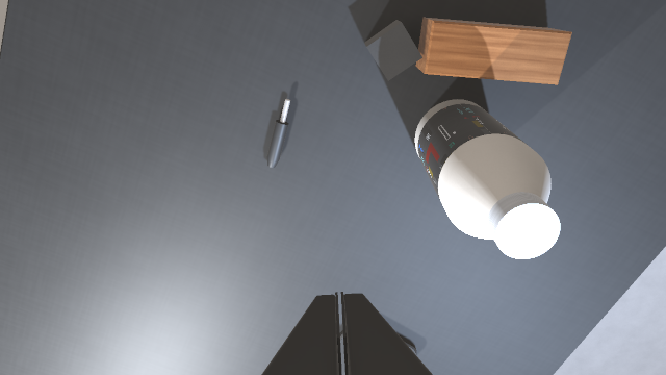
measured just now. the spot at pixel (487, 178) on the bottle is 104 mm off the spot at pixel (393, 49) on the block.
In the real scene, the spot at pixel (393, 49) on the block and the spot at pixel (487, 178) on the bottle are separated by 104 mm, point to point.
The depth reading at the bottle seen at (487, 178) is 211 mm.
